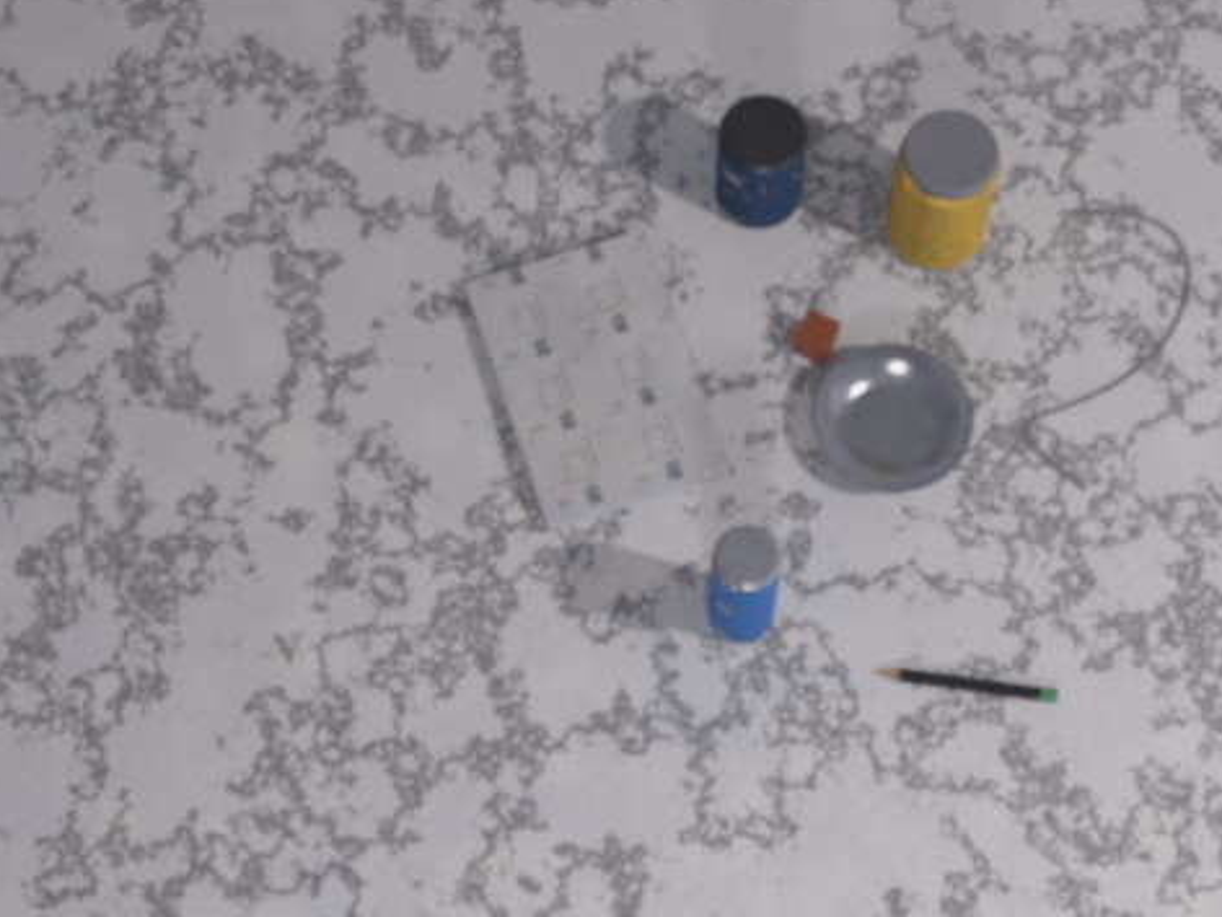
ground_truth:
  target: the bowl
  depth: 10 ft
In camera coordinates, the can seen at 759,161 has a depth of 10 ft.
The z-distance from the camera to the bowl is 10 ft.
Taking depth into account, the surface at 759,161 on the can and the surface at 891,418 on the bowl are 1 ft apart.
